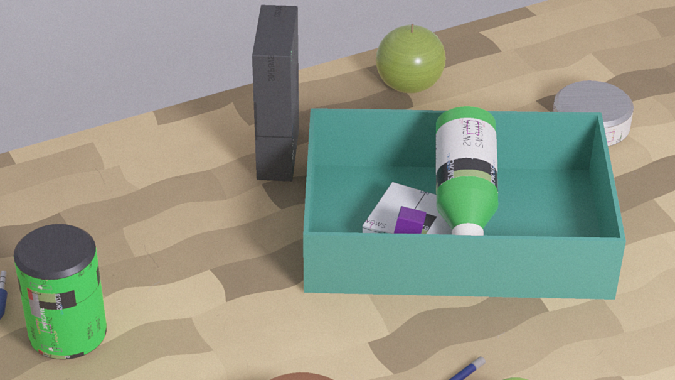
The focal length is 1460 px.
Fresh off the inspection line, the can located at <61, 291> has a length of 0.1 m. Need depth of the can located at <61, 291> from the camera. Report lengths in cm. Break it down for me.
True size ≈ 10.0 cm (given)
Endpoints: (50, 225), (72, 358)
Apparent size = √((72 - 50)² + (358 - 225)²) = 135 px
Distance = focal length · true size / apparent size = 1460 · 10.0 / 135 = 108.1 cm
